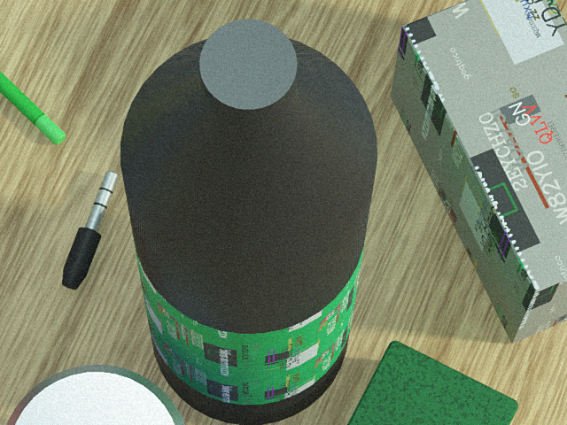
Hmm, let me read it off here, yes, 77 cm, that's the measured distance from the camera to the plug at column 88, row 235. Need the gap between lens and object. 77 cm
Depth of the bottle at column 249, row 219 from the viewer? 56.6 cm
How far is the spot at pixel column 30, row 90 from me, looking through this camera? 79.7 cm
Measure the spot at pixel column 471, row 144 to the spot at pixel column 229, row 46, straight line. 20.4 cm
